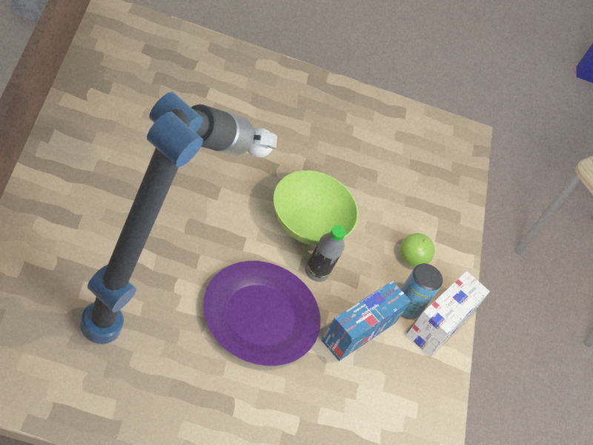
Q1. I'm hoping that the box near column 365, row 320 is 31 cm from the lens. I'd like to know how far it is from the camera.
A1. 220 cm

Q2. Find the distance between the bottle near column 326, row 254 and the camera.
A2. 226 cm

